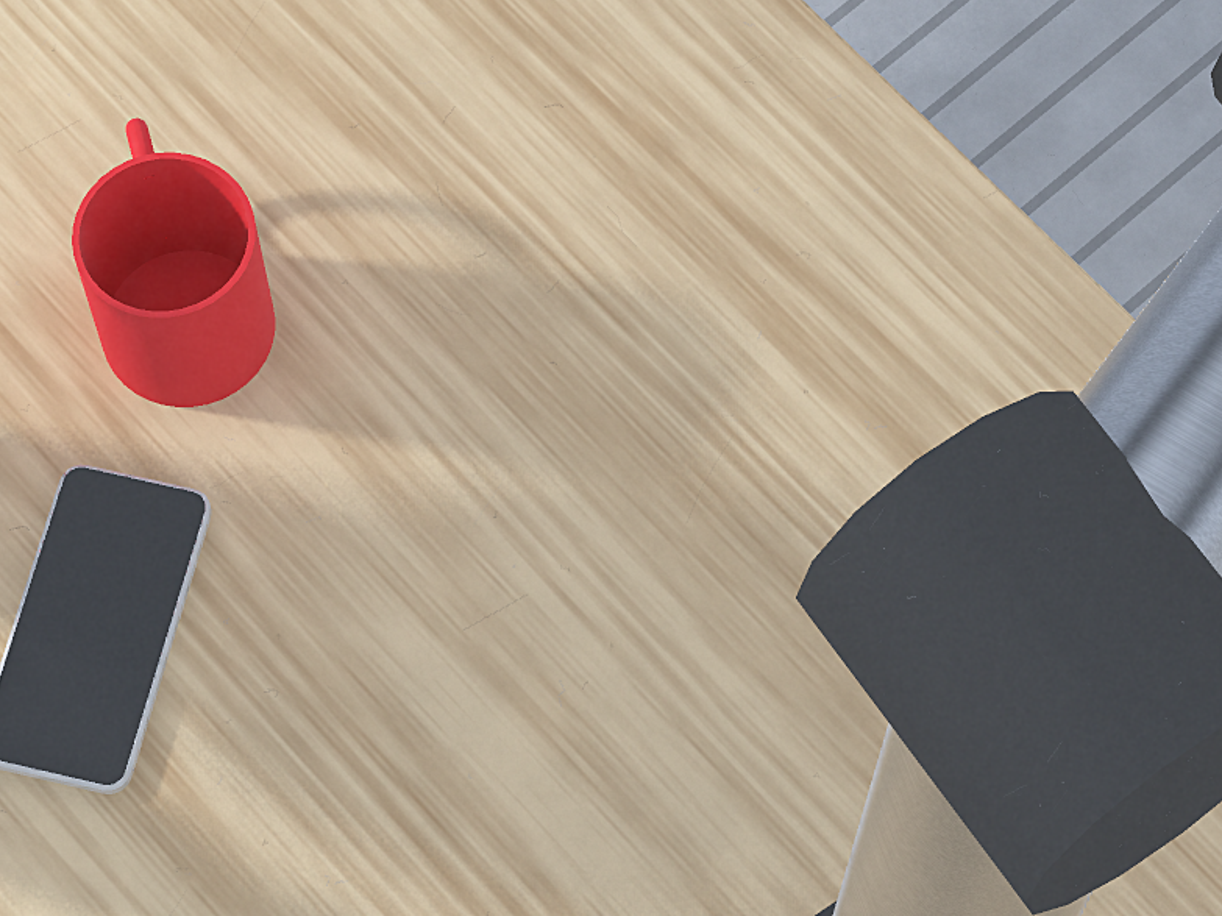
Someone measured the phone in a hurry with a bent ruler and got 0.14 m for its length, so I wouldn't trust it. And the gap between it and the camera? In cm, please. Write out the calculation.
Actual size: about 14.2 cm
Edges: (47, 779), (139, 477)
Size in the image = sqrt((139 - 47)^2 + (779 - 477)^2) = 316 px
Focal length: about 3970 px
Depth = focal length * actual size / size in the image = 3970 * 14.2 / 316 = 178.4 cm
